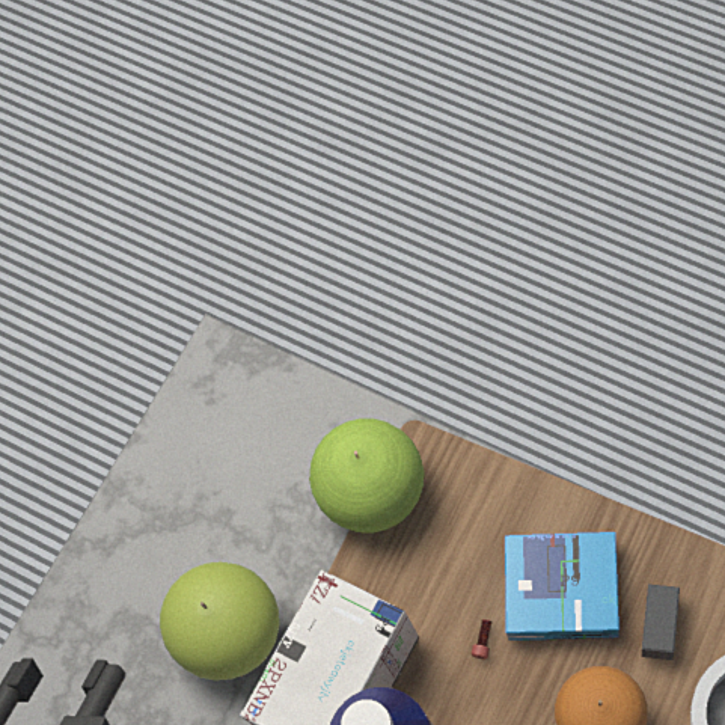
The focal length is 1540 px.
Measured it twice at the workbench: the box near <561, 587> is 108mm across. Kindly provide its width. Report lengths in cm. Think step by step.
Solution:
Physical size = 10.8 cm (from the question)
No estimate is needed, so the answer is 10.8 cm.
